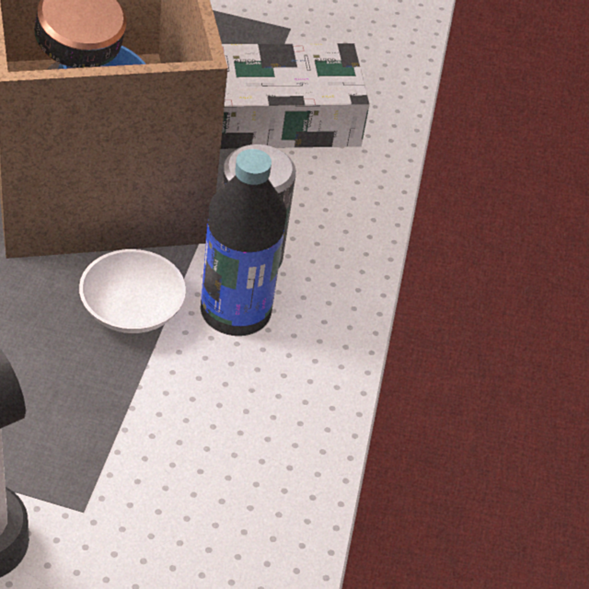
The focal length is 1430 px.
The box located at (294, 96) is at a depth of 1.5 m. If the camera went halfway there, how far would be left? It works out to 0.75 m.
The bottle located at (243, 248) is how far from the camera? The depth of the bottle located at (243, 248) is 1.27 m.
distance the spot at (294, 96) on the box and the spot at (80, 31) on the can The segment joining the spot at (294, 96) on the box and the spot at (80, 31) on the can has a length of 0.25 m.
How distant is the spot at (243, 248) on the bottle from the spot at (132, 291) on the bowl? The distance from the spot at (132, 291) on the bowl to the spot at (243, 248) on the bottle is 0.16 m.
